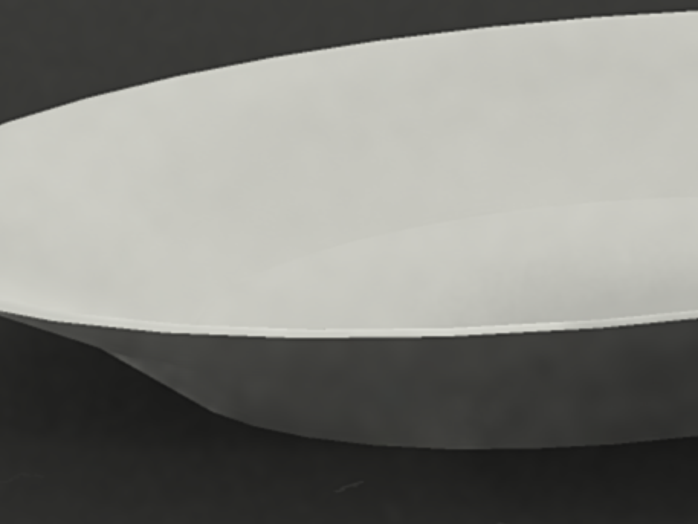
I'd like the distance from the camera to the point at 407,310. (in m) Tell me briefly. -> It's 0.482 metres away.
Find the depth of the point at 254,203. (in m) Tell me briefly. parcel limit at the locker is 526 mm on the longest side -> 0.523 metres or so.
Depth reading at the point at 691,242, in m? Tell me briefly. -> Depth: 0.503 metres.
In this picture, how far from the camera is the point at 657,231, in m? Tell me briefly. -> Somewhere near 0.51 metres.
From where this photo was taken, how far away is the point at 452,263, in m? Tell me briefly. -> Around 0.504 metres.
